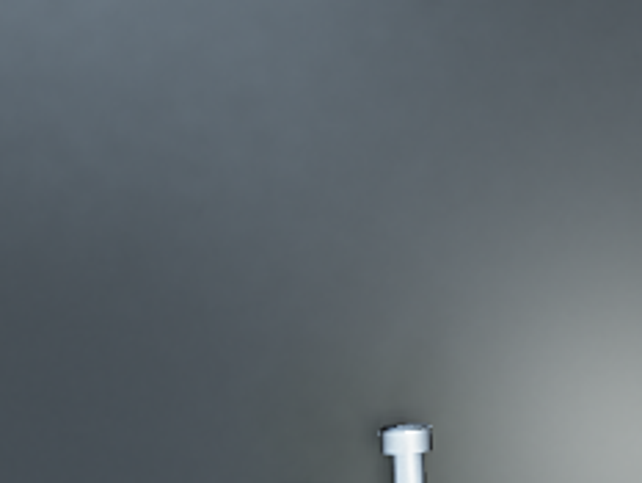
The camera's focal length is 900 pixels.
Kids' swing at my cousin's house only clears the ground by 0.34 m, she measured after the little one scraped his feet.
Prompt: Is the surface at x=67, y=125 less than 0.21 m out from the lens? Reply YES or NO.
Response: NO

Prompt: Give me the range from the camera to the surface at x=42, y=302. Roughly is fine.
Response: That's 0.28 m.

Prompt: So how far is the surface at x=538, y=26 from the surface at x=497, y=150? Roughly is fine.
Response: My estimate is 0.04 m.

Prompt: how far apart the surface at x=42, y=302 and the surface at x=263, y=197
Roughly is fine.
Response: About 0.08 m, straight-line.

